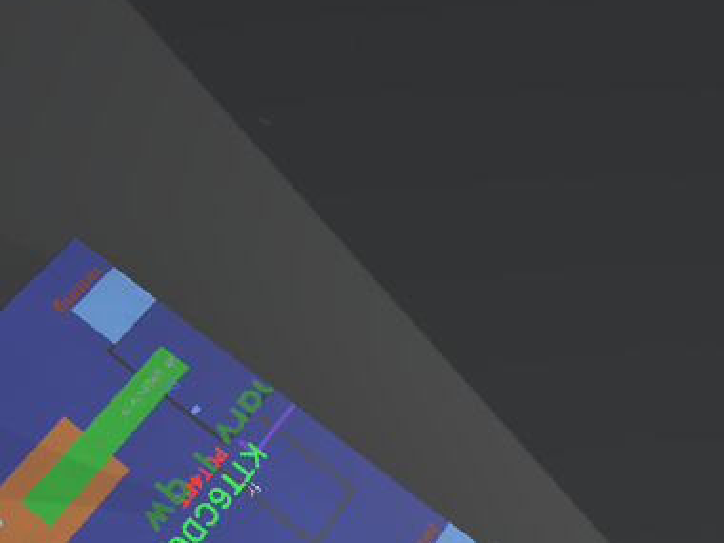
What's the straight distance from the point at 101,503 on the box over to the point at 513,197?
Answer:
162 mm
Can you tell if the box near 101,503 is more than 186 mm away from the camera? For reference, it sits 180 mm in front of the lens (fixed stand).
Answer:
no
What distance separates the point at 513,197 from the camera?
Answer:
268 mm
